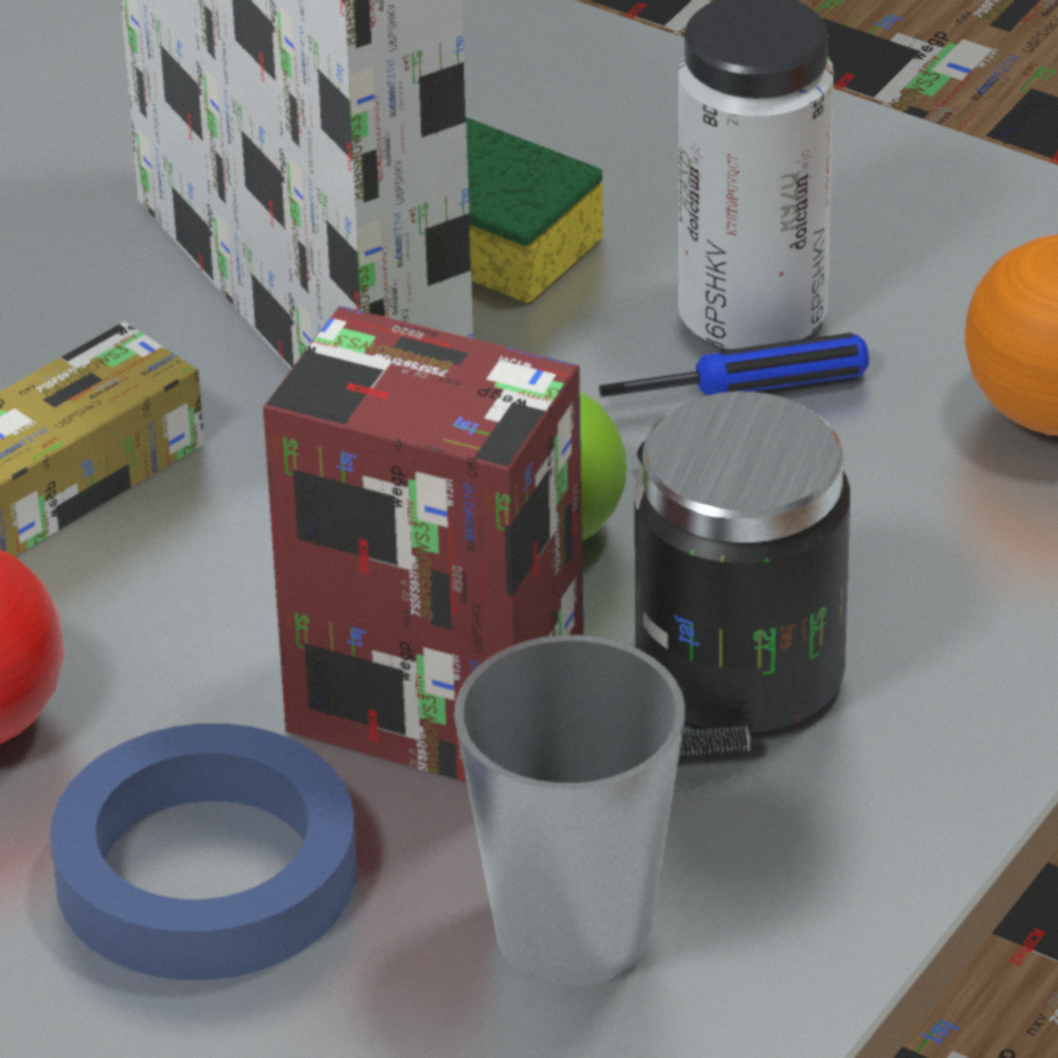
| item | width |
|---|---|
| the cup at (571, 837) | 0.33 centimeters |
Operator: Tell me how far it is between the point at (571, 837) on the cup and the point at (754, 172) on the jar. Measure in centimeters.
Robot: About 37 centimeters.
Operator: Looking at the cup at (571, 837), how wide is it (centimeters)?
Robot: I think there's been a mix-up: it looks like 7 centimeters, not 0.33 centimeters.
